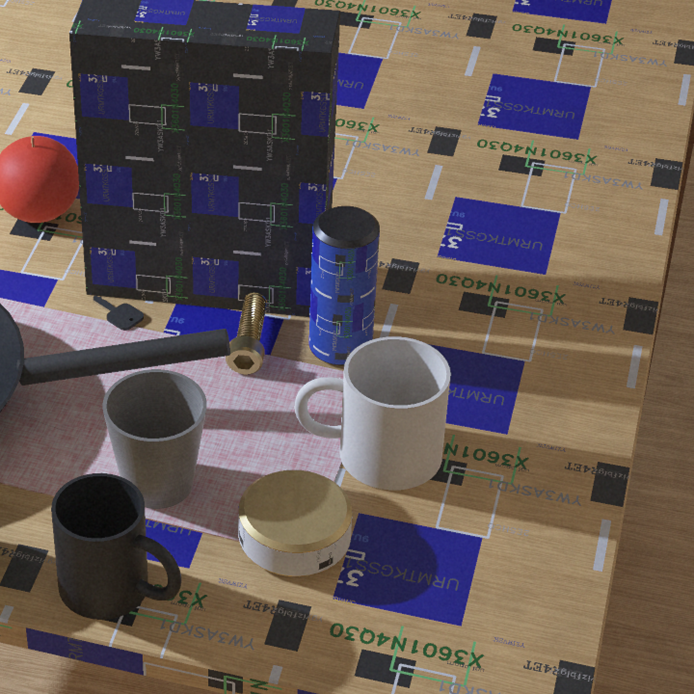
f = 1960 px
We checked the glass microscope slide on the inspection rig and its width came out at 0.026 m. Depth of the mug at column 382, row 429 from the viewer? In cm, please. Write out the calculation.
Actual size ≈ 11.3 cm
Opposite edges: (340, 458), (443, 356)
Size in the image = √((443 − 340)² + (458 − 356)²) = 145 px
Depth = focal length × actual size / size in the image = 1960 × 11.3 / 145 = 152.7 cm
